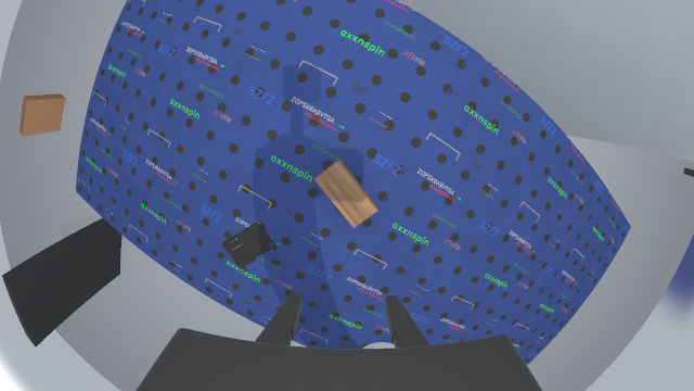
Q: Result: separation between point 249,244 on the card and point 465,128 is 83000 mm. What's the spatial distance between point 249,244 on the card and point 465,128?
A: It looks closer to 375 mm, so I'd double-check that 83000 mm.
